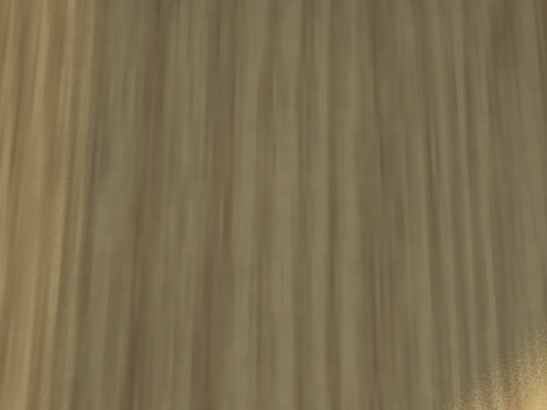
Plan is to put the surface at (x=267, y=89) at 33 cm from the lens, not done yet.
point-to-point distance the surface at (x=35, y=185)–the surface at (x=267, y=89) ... 8.7 cm.
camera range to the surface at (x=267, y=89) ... 47.3 cm.
